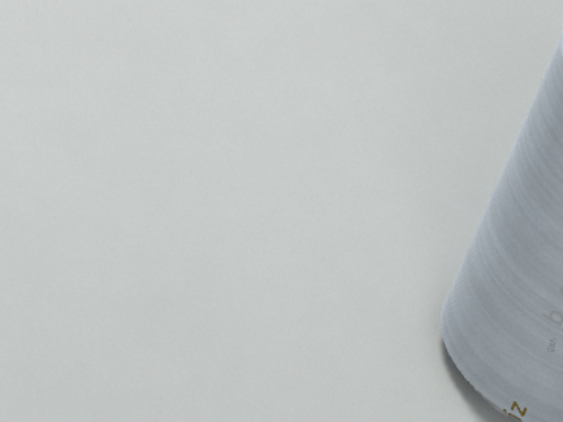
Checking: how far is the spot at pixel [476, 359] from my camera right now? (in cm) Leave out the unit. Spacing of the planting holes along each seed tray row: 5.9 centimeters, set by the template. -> 179
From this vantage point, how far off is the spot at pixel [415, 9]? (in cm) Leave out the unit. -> 197
